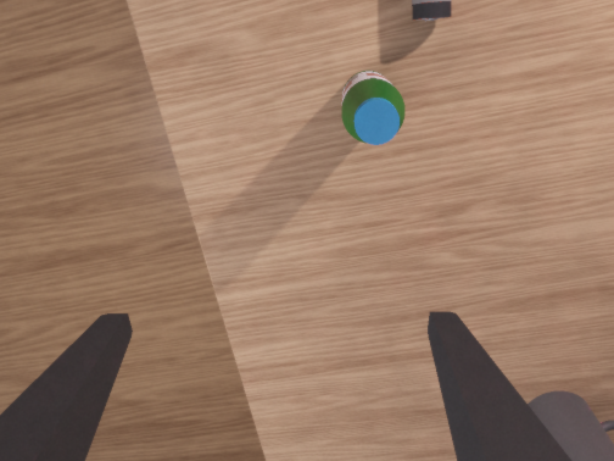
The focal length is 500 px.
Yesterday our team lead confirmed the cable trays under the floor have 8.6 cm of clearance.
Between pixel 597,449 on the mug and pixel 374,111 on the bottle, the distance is 41.8 cm.
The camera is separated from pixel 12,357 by 138.7 cm.
